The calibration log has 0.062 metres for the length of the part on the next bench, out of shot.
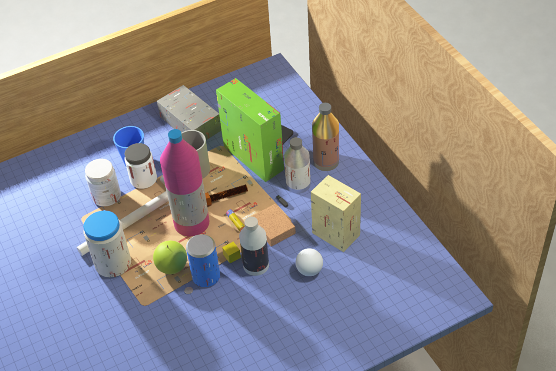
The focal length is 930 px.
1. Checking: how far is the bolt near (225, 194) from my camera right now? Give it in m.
About 2.33 metres.
